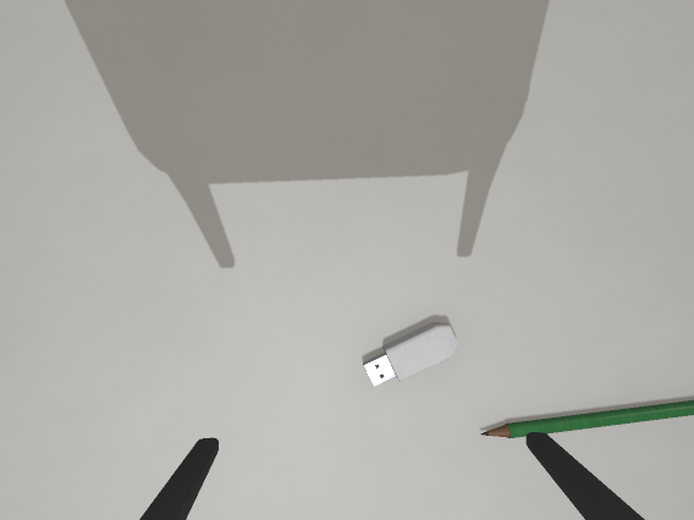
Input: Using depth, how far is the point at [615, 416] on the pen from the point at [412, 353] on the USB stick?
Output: 11 cm
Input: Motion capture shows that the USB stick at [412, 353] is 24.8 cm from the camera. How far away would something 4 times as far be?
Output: 99.2 cm
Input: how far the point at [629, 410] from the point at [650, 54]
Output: 19.1 cm
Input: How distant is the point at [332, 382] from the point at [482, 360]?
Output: 8.1 cm
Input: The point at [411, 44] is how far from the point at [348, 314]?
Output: 14.1 cm
